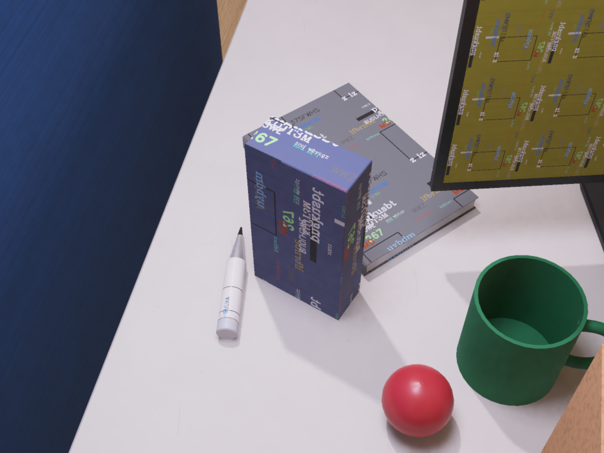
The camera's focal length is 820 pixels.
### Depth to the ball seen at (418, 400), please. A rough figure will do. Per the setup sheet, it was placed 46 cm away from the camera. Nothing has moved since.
46 cm

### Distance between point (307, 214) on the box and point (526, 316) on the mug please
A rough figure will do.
16 cm

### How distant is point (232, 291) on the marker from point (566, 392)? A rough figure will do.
22 cm

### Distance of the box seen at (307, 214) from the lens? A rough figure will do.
47 cm

